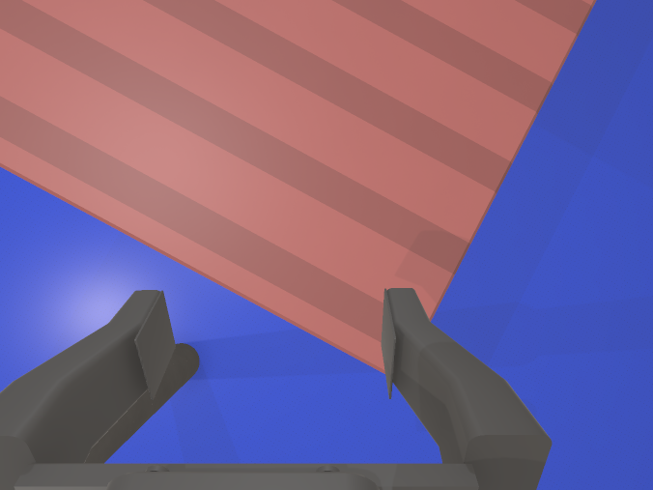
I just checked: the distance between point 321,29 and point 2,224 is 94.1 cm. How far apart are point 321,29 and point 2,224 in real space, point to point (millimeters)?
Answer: 941 mm
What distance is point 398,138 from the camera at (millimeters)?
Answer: 201 mm
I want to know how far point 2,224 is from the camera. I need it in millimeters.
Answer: 895 mm
